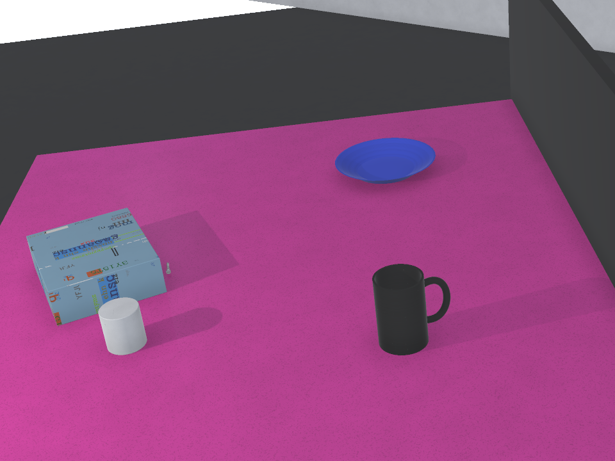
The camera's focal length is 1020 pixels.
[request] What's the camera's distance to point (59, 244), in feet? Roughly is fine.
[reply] It's 5 ft away.
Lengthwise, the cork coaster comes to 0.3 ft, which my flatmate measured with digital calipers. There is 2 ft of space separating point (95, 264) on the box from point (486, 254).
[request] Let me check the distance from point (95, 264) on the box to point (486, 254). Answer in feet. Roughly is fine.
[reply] 2 ft, as you mentioned.
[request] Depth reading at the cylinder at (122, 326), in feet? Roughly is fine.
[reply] That's 5 ft.
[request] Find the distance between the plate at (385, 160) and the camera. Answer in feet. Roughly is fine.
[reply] 6 ft from the camera.
